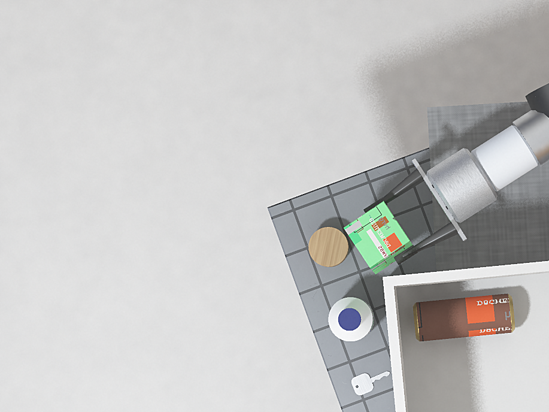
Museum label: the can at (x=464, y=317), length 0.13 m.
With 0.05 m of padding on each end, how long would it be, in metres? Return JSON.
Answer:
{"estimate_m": 0.23}
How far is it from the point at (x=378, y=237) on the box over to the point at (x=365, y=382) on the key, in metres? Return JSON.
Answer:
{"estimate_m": 0.24}
